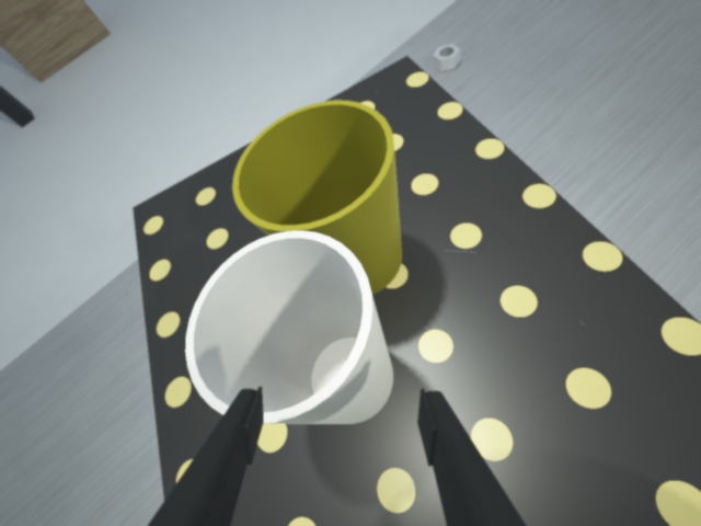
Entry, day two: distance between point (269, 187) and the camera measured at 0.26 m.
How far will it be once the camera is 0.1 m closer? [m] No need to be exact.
0.16 m
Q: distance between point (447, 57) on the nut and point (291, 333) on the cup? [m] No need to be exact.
0.34 m
